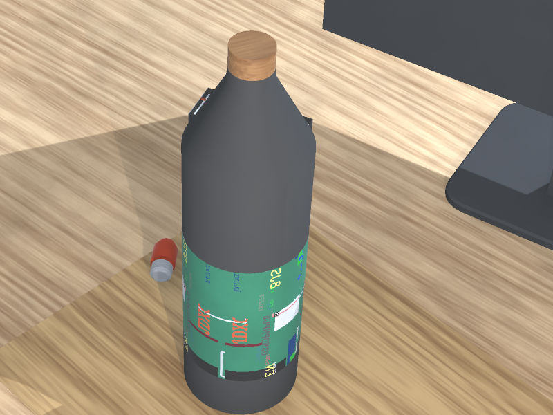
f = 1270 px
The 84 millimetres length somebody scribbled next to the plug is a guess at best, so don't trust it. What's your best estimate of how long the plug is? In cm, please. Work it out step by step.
Distance from the camera ≈ 104.9 cm
Edge pixels: (159, 281), (167, 238)
Size in pixels = √((167 - 159)² + (281 - 238)²) = 44 px
True size = distance from the camera × size in pixels / focal length = 104.9 × 44 / 1270 = 3.6 cm
